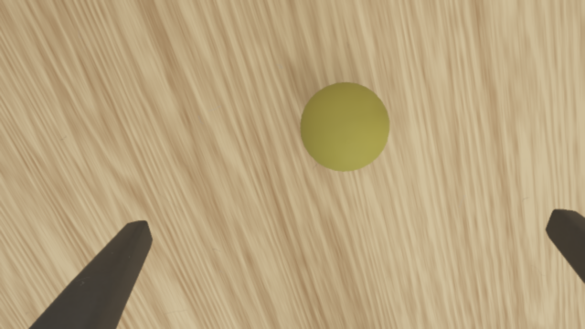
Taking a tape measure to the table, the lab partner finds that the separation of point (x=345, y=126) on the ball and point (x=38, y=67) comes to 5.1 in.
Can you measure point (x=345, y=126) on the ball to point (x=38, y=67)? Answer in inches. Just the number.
5.1
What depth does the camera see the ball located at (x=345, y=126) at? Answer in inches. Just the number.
5.6
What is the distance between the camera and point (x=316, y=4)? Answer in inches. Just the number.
6.3
